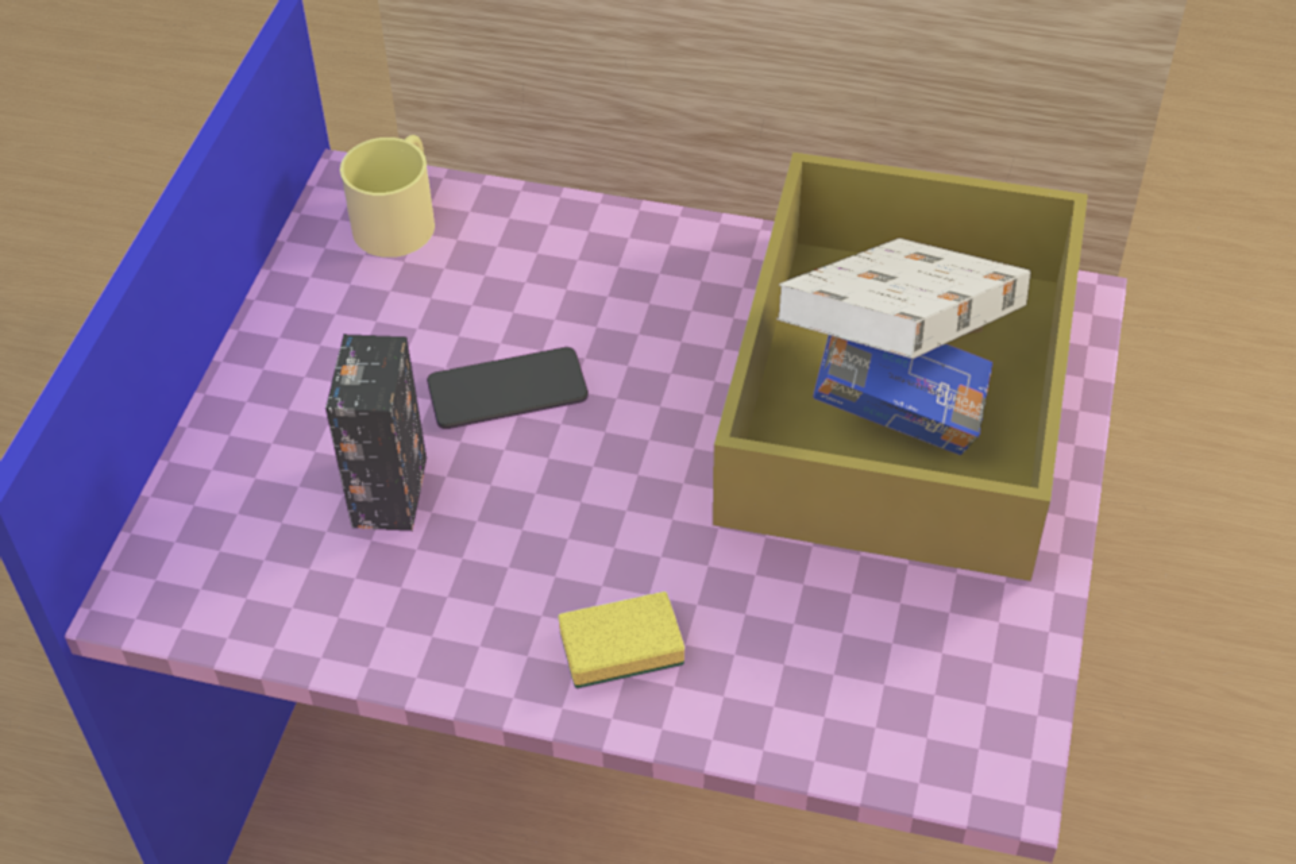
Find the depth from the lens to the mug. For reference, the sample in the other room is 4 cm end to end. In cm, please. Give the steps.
Real size ≈ 12.6 cm
Edge pixels: (378, 139), (399, 255)
Size in the image = √((399 − 378)² + (255 − 139)²) = 118 px
Focal length ≈ 1890 px
Depth = focal length × real size / size in the image = 1890 × 12.6 / 118 = 201.8 cm
